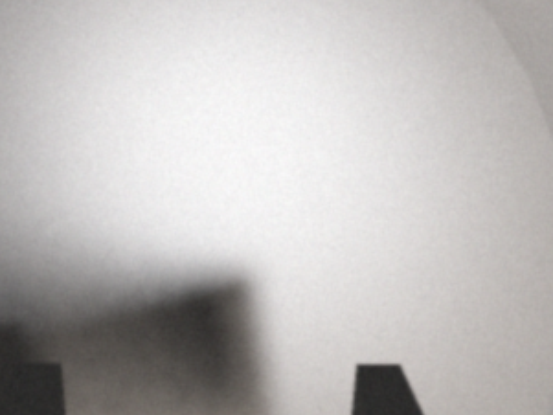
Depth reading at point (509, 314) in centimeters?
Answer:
about 10.7 cm
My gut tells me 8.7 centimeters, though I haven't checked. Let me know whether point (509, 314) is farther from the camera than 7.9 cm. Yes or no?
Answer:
yes
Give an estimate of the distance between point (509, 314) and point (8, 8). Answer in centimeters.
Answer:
about 7.2 cm
